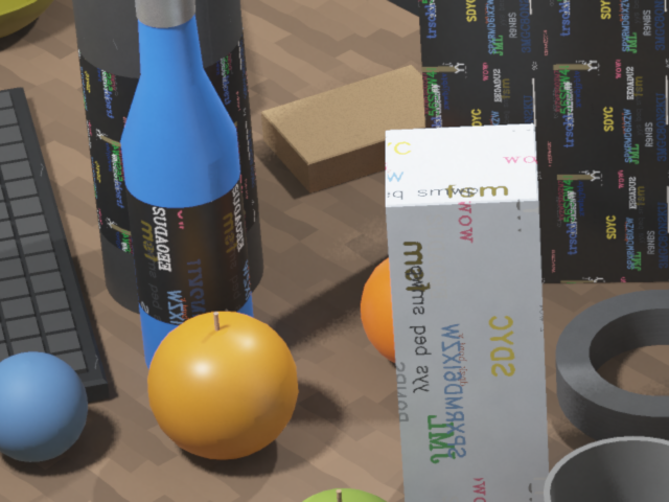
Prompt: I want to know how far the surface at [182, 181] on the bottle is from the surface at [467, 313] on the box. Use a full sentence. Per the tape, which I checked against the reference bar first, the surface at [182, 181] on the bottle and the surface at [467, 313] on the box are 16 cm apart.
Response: Between the surface at [182, 181] on the bottle and the surface at [467, 313] on the box, the distance is 16 cm.

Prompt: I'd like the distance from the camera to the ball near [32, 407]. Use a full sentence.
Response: The camera depth at the ball near [32, 407] is 153 cm.

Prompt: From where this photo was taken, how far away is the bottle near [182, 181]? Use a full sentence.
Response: The bottle near [182, 181] has a depth from the camera of 153 cm.

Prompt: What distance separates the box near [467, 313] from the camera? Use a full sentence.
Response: The z-distance from the camera to the box near [467, 313] is 143 cm.

